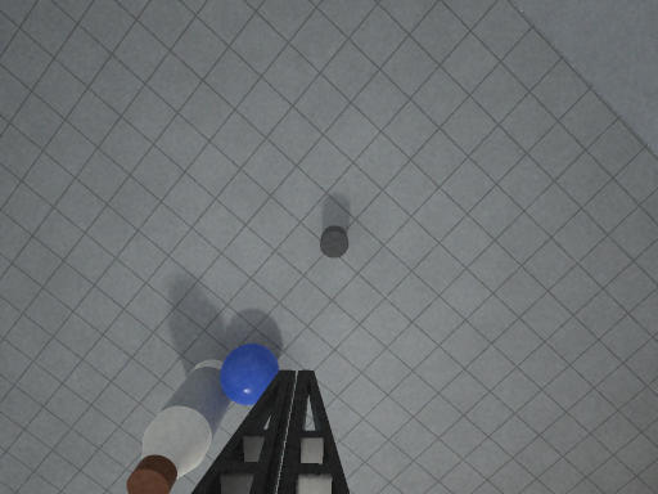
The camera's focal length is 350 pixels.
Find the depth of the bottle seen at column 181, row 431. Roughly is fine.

27 centimetres.

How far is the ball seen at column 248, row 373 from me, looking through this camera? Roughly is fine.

31 centimetres.

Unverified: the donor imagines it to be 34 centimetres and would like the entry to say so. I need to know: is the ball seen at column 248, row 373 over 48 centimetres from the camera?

Nope.

